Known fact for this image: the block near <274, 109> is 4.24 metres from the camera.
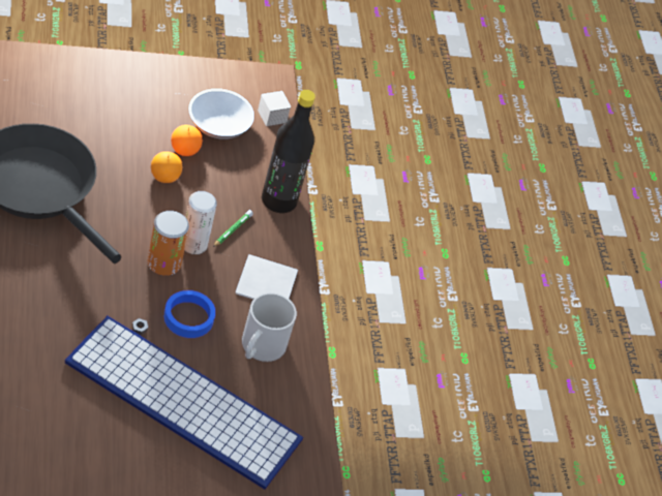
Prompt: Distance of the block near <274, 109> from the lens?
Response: 4.24 metres

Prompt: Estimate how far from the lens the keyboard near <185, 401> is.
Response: 3.59 metres

